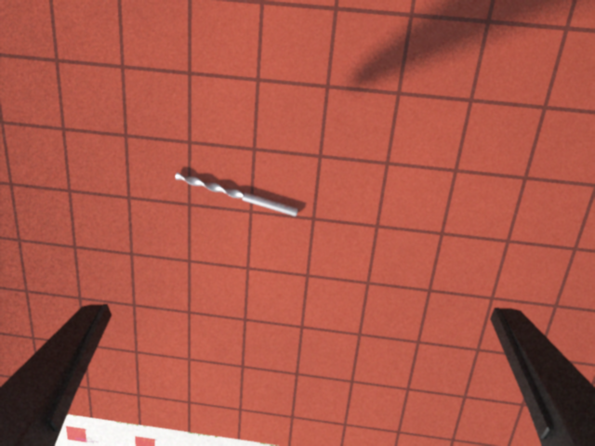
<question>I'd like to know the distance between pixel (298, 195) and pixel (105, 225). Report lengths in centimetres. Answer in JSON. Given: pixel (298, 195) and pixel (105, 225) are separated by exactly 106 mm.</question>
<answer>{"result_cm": 10.6}</answer>
